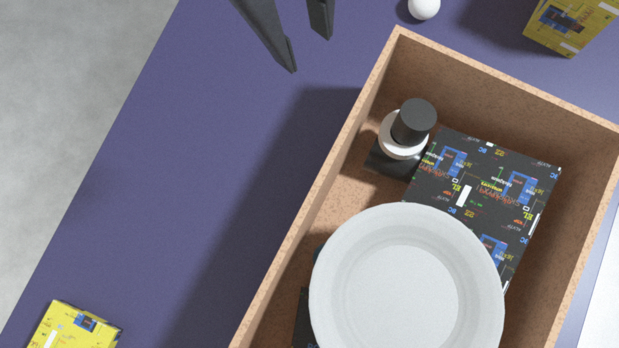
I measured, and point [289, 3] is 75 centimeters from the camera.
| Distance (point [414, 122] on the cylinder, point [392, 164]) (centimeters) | 8 |
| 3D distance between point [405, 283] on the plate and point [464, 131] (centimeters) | 25 |
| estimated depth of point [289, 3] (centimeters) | 75 |
